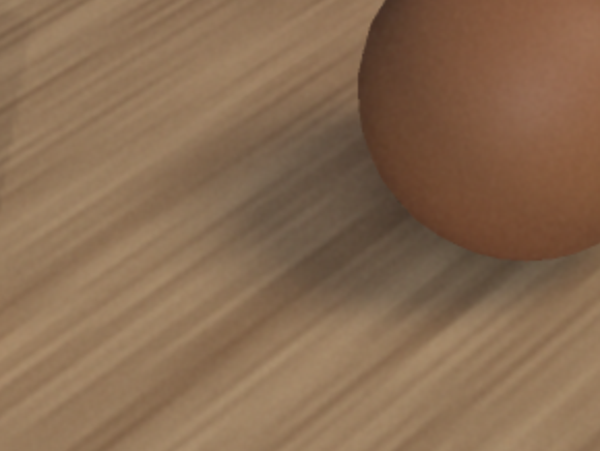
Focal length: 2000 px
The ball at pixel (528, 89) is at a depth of 12 inches.
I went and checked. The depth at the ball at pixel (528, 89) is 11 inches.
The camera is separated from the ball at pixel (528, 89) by 11 inches.
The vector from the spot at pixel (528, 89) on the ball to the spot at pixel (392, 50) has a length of 1 inch.
